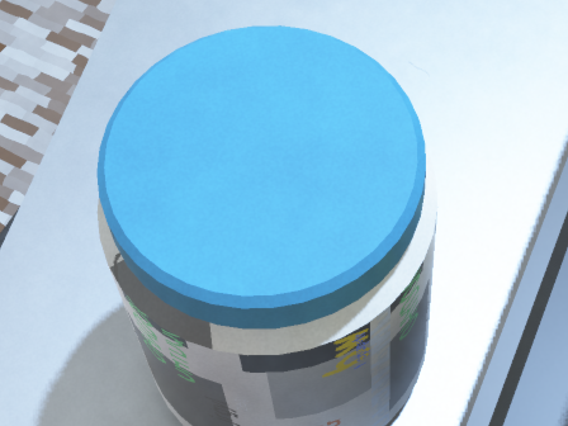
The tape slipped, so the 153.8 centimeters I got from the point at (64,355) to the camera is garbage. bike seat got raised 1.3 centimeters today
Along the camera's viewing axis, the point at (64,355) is 39.3 centimeters out.
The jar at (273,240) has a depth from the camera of 28.8 centimeters.
